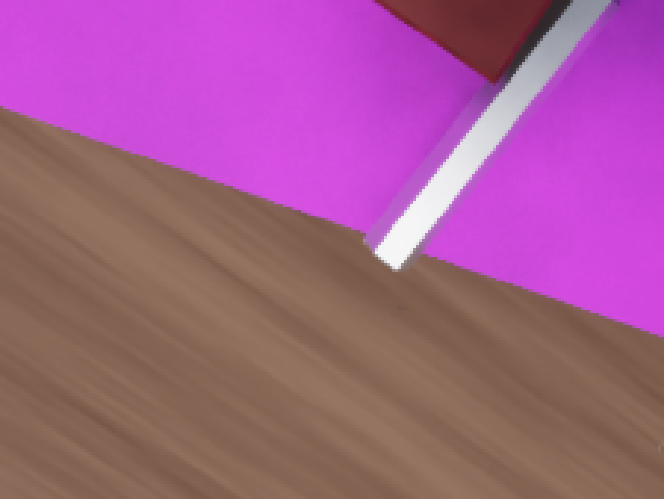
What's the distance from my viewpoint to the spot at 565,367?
About 20.4 centimetres from the camera.
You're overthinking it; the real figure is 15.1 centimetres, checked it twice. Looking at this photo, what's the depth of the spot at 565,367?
It's 15.1 centimetres away.
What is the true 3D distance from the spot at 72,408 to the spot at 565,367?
Straight line: 6.9 centimetres.
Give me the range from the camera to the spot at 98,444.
Depth: 15.9 centimetres.
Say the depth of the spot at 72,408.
15.8 centimetres.
